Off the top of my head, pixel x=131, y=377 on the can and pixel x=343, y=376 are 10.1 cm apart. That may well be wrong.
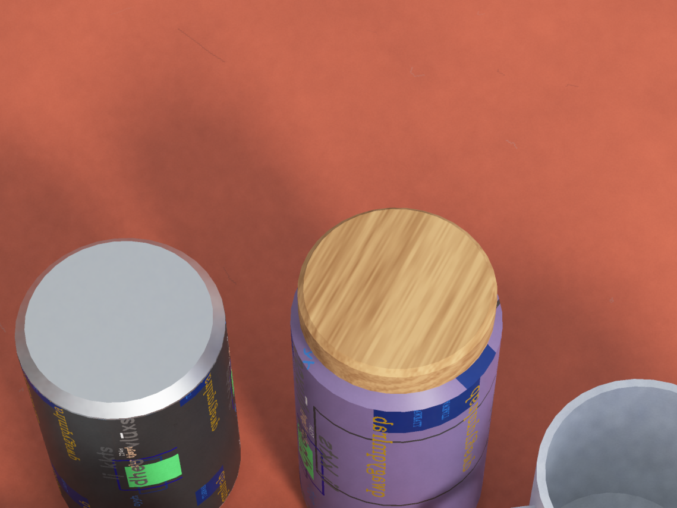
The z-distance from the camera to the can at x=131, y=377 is 63.1 cm.
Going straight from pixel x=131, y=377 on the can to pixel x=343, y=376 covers 7.8 cm.
